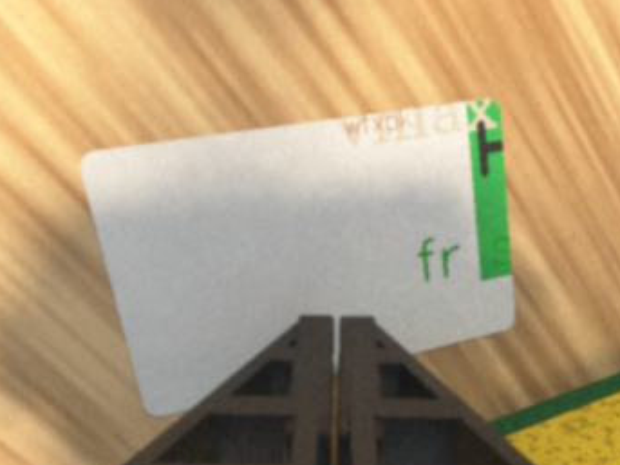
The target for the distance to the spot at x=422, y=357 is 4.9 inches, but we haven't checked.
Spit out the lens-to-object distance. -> The spot at x=422, y=357 sits about 4.1 inches away.
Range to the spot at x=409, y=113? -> It's about 3.8 inches away.
